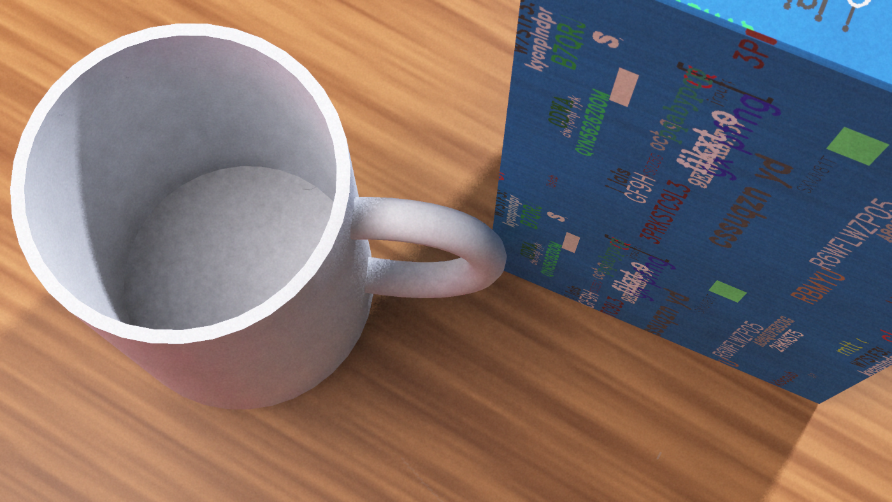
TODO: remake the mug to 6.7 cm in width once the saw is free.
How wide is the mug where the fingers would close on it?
It measures about 7.4 cm.
